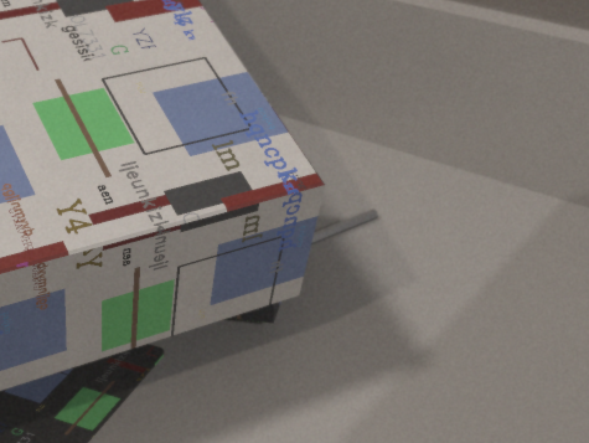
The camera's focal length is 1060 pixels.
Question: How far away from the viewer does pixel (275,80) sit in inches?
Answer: 20.7

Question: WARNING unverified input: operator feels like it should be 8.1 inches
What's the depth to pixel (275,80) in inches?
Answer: 20.7

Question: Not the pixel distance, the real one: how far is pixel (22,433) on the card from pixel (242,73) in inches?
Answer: 5.3

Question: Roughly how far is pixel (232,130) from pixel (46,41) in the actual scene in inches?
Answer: 2.7

